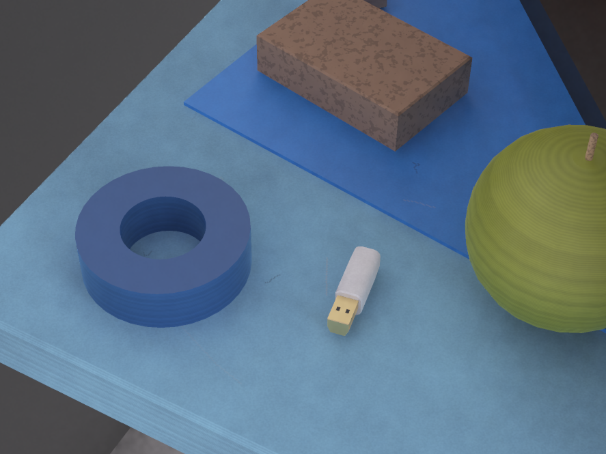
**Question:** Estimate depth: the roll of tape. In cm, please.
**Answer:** 44.5 cm

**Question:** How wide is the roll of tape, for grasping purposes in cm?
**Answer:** 6.3 cm

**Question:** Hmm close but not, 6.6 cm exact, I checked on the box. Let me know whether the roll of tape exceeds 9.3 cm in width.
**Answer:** no

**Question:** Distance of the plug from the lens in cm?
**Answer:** 47.2 cm

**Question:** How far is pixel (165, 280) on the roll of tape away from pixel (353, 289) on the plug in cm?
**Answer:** 7.1 cm

